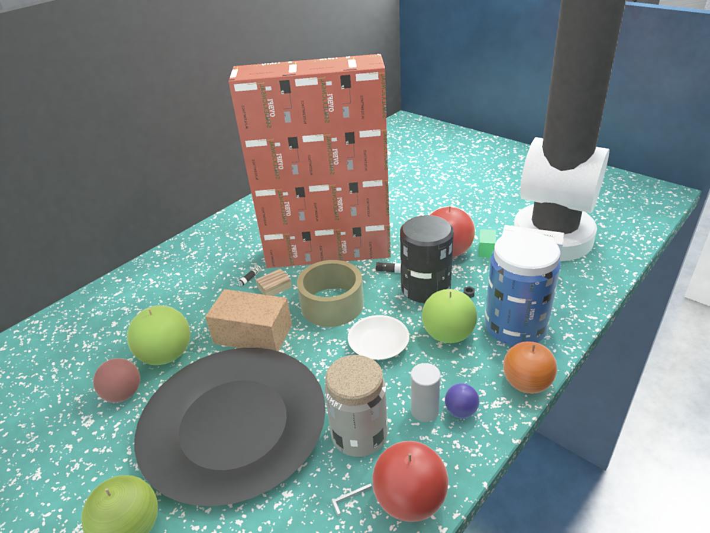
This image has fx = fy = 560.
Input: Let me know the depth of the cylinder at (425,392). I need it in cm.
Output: 62.5
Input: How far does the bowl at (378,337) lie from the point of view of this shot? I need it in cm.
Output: 76.7
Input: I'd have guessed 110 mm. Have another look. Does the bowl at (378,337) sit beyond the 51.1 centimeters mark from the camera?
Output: Yes.
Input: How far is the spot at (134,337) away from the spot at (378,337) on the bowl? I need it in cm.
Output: 31.7
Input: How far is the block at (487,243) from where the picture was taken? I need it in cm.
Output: 88
